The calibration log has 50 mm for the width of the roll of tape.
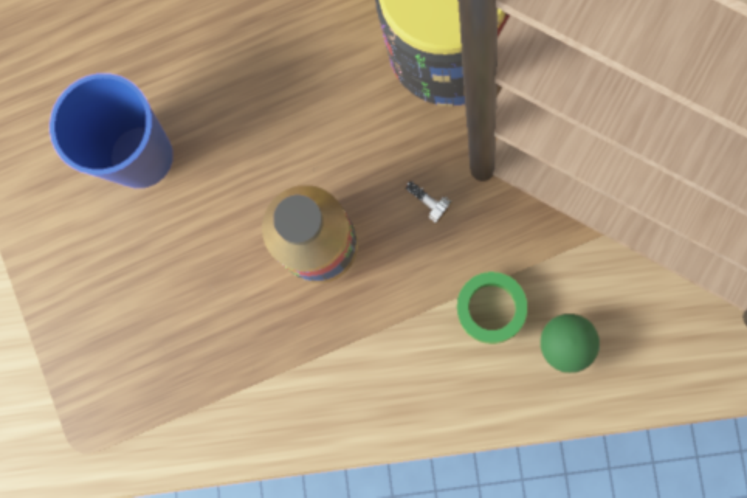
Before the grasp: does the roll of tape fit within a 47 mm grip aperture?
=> no
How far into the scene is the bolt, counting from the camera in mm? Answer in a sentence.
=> The depth is 1066 mm.
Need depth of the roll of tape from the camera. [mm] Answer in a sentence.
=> It's 1044 mm away.
